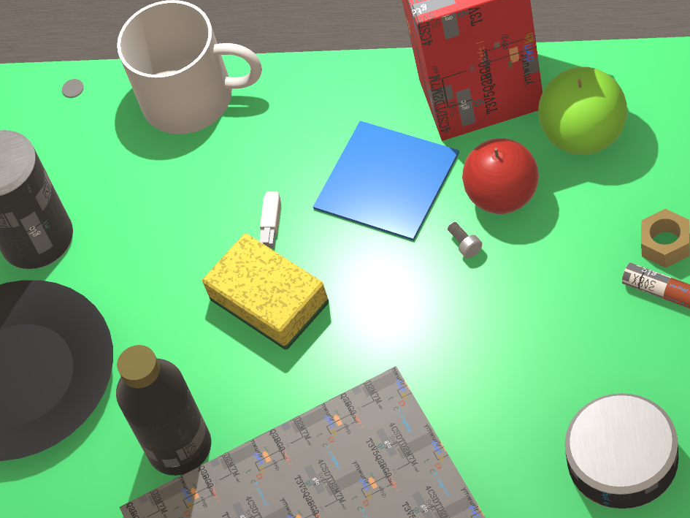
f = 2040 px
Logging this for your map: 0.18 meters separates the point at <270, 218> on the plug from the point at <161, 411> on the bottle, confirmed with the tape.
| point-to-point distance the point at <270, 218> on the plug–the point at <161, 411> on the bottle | 0.18 meters. |
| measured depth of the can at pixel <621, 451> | 1.11 meters. |
